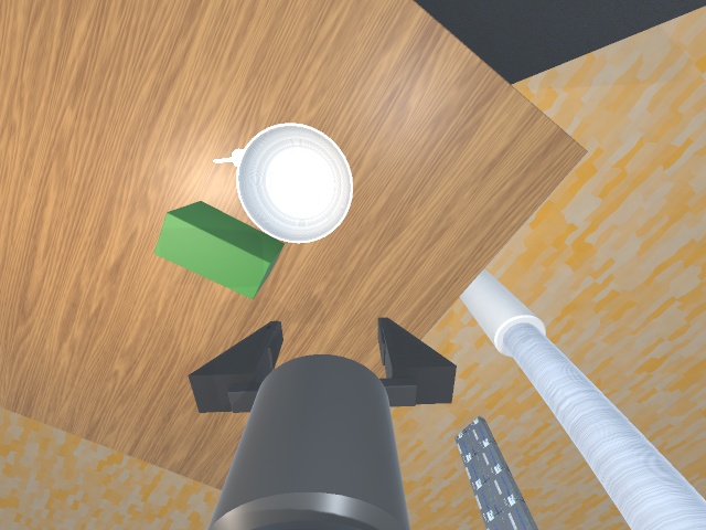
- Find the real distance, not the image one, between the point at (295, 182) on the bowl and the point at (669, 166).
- 140.3 cm
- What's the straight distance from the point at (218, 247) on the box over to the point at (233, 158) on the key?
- 13.7 cm
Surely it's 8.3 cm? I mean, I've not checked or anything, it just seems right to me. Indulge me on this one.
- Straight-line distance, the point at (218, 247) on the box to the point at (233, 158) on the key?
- 13.7 cm
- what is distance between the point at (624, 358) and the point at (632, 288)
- 37.9 cm
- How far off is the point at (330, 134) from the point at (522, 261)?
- 108.2 cm
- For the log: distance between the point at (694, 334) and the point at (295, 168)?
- 192.8 cm
